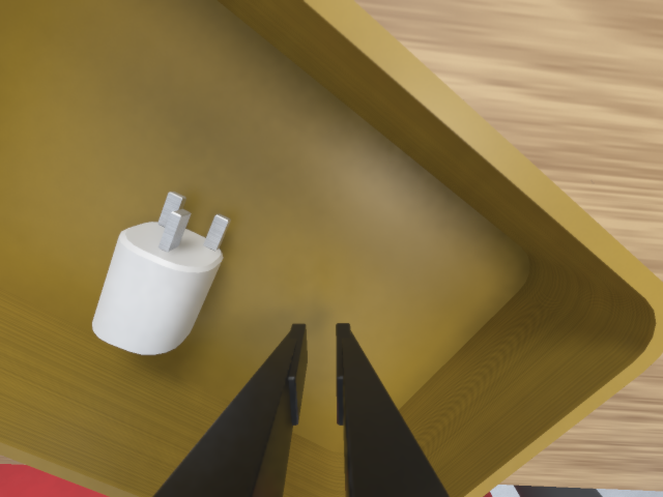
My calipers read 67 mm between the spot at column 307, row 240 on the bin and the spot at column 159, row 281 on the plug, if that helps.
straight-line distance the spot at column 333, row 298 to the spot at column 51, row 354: 145 mm
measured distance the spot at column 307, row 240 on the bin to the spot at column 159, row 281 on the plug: 67 mm
